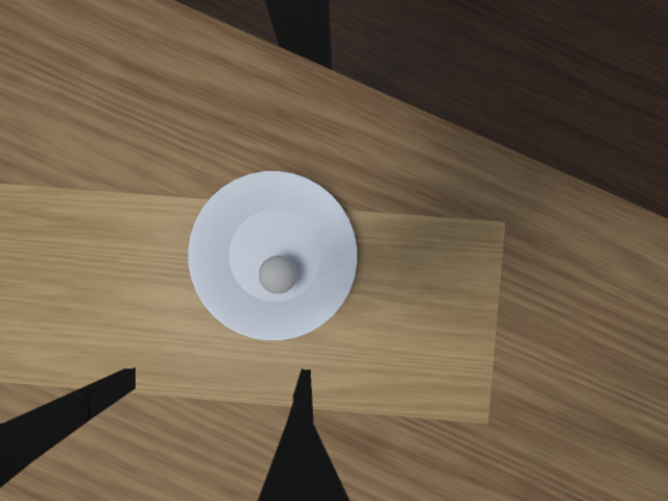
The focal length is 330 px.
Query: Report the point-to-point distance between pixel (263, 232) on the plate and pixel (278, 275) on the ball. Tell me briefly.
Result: Around 2.5 inches.
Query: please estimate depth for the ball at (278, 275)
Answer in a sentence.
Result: Its depth is about 12.9 inches.
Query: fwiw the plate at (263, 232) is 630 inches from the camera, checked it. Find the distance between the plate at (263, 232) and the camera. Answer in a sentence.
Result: 630 inches can't be right. It looks like about 14.4 inches.
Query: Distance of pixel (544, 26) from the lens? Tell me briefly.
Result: Somewhere near 49.8 inches.
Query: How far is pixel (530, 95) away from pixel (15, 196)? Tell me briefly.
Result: Roughly 59.6 inches.
